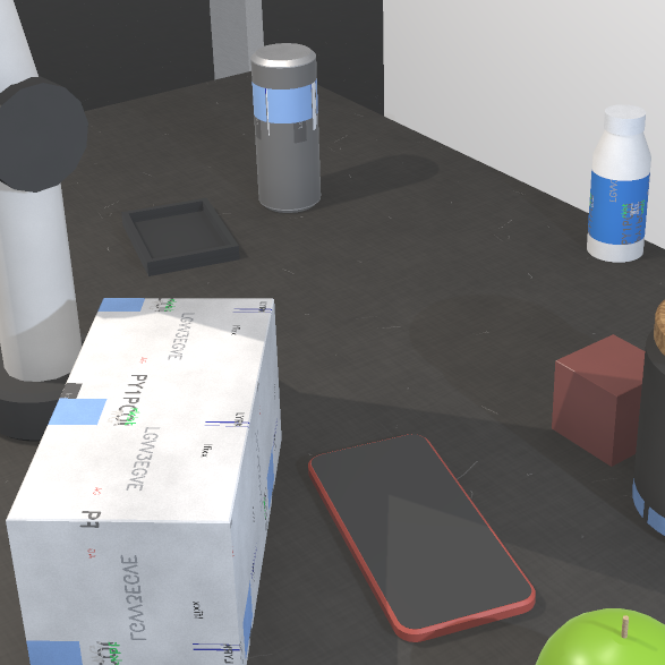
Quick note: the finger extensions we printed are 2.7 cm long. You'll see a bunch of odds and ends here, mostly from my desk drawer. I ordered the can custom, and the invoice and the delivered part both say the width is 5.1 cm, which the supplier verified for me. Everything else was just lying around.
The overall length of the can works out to 13.9 cm.
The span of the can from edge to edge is 5.1 cm.
